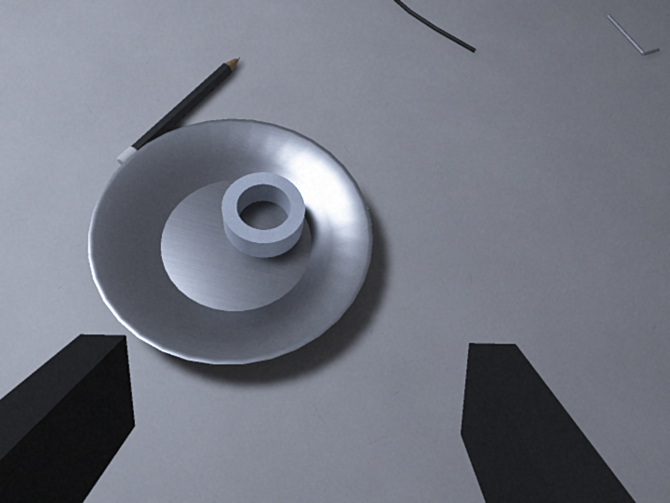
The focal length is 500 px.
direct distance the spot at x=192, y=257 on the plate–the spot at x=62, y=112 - 144 millimetres
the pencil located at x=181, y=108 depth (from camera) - 339 millimetres
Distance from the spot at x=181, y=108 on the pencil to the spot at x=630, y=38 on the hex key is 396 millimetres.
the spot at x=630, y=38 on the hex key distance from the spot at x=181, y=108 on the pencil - 396 millimetres
